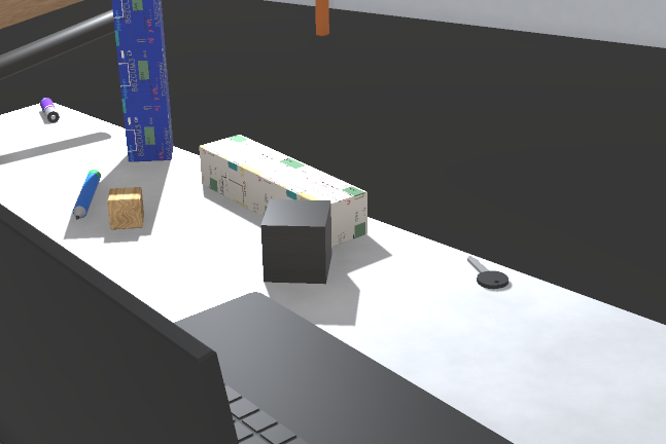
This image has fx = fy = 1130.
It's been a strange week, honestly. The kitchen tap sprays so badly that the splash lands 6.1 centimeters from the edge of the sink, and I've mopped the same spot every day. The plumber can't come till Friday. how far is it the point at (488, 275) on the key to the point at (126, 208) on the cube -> 32 centimeters
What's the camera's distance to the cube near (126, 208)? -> 98 centimeters
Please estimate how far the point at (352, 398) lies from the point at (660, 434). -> 19.3 centimeters
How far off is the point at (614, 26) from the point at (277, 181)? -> 339.7 centimeters
